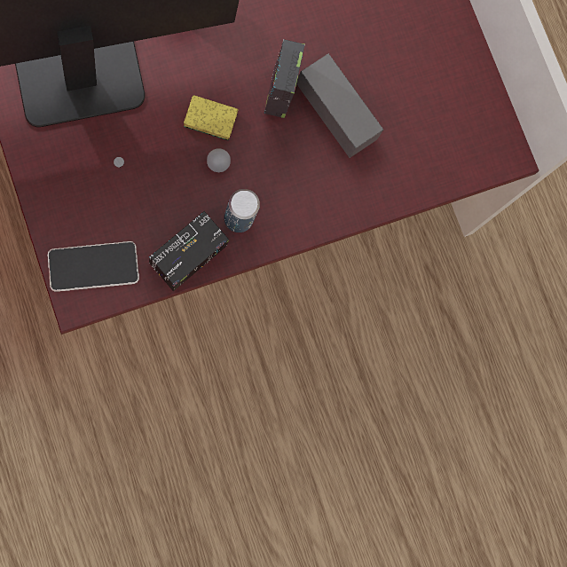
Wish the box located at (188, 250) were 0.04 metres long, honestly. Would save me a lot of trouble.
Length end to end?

0.13 metres.

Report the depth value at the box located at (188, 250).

2.47 metres.

